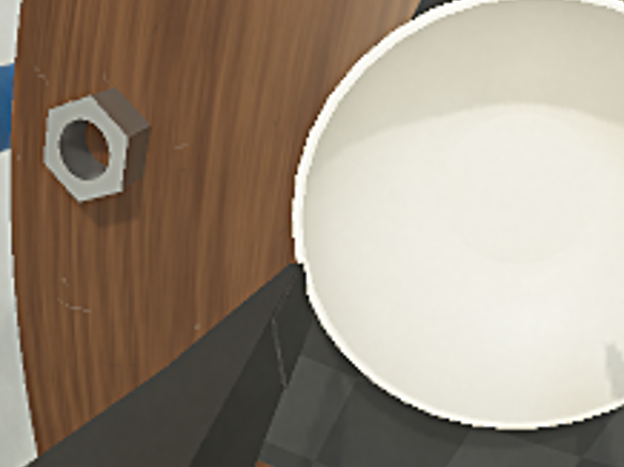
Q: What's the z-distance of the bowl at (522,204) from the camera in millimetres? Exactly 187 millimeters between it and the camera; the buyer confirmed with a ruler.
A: 187 millimeters from the camera.
